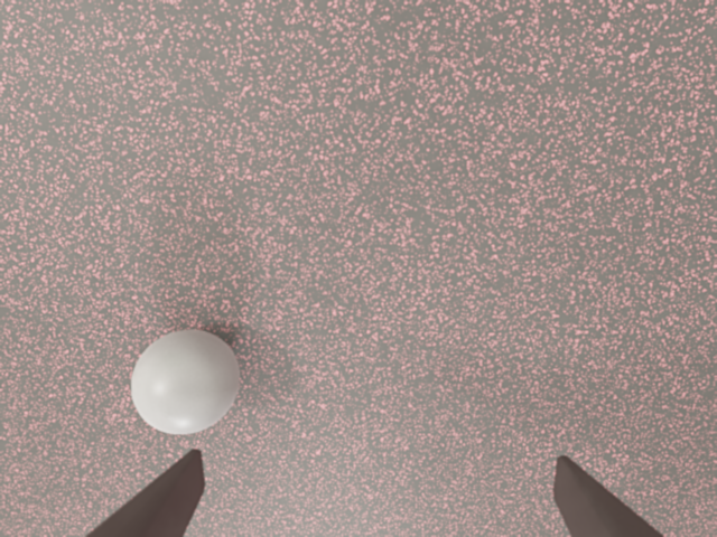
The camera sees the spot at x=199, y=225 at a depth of 18cm.
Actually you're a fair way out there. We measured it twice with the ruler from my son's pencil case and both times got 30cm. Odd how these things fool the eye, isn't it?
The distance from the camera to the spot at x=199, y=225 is 30cm.
